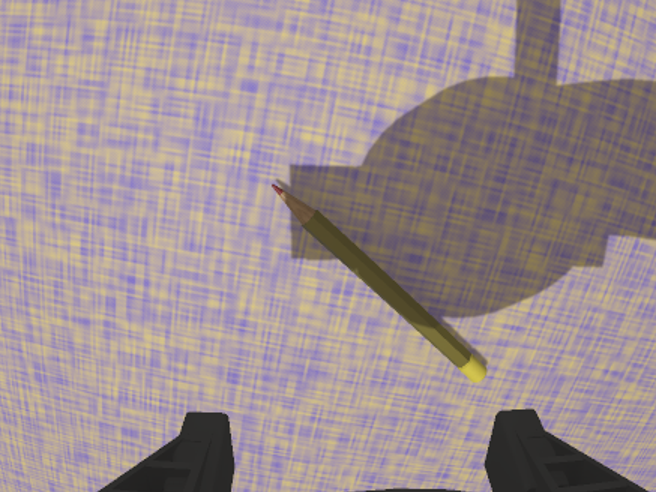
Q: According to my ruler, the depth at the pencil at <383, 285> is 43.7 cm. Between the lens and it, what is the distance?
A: 43.7 cm
